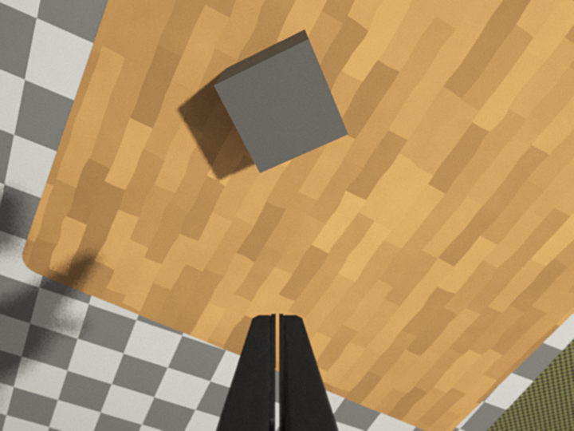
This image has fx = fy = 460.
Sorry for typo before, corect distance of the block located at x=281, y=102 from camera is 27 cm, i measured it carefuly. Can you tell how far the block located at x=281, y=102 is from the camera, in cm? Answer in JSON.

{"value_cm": 27}

